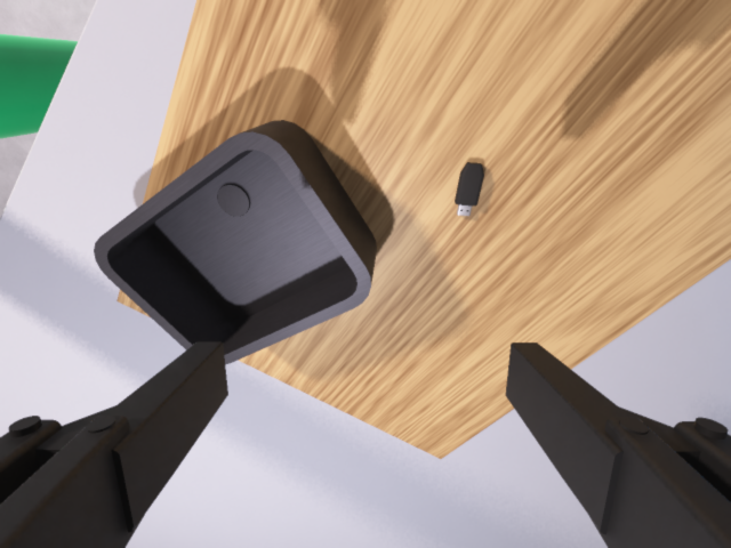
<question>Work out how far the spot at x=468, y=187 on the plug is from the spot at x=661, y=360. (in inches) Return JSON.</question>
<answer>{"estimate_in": 8.1}</answer>
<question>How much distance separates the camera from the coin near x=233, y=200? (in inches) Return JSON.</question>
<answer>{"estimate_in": 8.5}</answer>
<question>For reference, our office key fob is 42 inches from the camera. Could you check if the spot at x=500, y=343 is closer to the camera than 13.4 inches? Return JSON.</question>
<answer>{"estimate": true}</answer>
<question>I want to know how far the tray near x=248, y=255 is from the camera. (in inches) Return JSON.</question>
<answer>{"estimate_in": 9.3}</answer>
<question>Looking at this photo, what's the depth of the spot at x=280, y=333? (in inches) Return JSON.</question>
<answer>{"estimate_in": 8.5}</answer>
